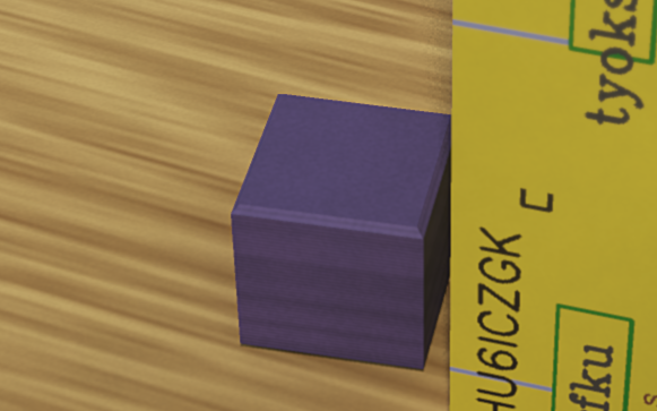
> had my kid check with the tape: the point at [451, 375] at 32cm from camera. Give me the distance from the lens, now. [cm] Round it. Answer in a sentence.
The camera is 32cm from the point at [451, 375].
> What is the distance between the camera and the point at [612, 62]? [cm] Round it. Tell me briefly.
28cm.
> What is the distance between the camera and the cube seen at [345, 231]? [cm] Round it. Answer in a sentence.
It's 33cm away.
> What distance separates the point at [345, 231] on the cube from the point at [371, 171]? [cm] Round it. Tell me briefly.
Straight line: 1cm.
